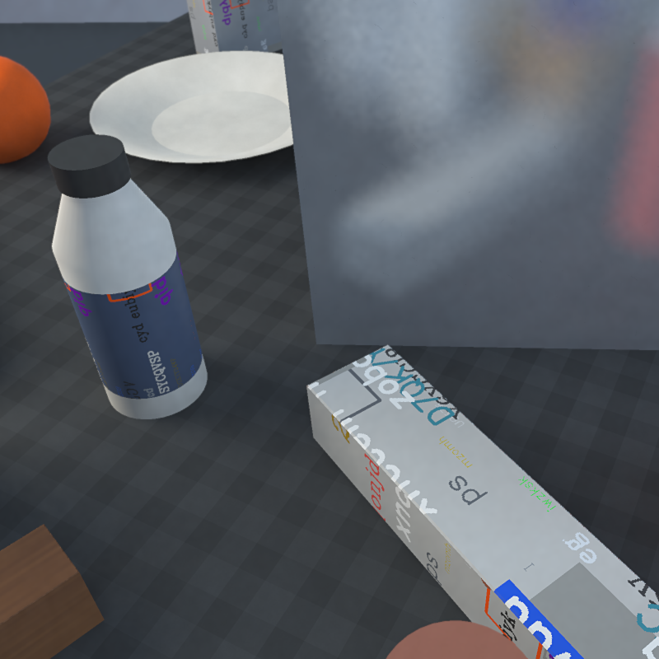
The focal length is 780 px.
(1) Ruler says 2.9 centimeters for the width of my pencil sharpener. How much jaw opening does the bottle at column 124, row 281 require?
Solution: 4.9 centimeters.
